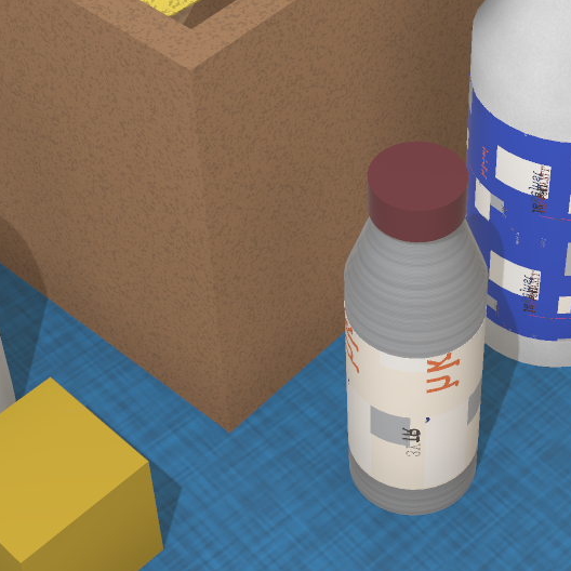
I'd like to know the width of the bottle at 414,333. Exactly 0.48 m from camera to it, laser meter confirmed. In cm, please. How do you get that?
Depth ~ 48.0 cm (from the question)
Opposite edges: (345, 328), (485, 328)
Span in pixels = 485 - 345 = 140 px
Focal length ~ 1530 px
True span = depth * span in pixels / focal length = 48.0 * 140 / 1530 = 4.4 cm
